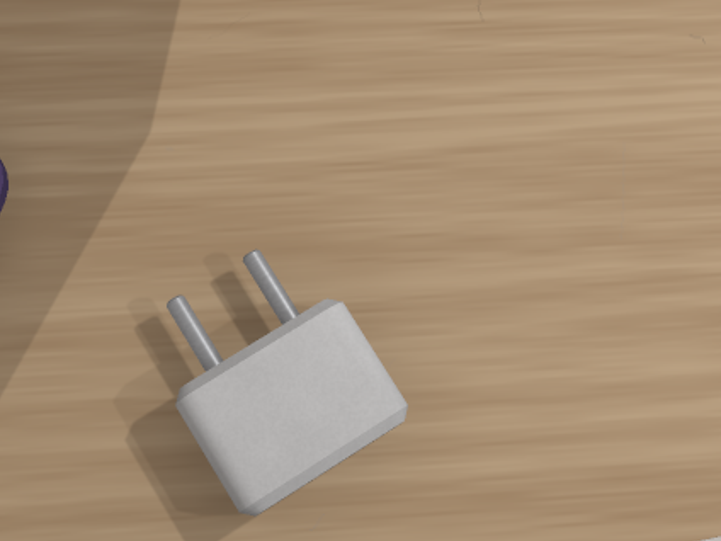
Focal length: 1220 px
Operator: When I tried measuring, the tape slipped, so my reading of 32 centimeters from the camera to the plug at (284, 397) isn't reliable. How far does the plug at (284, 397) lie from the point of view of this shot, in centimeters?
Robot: Looks like 25 centimetres.
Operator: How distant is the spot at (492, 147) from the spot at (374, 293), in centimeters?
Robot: About 4.4 centimetres.
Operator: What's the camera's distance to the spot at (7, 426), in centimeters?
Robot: Roughly 26.3 centimetres.
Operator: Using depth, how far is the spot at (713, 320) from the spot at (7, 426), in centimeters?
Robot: roughly 15.8 centimetres
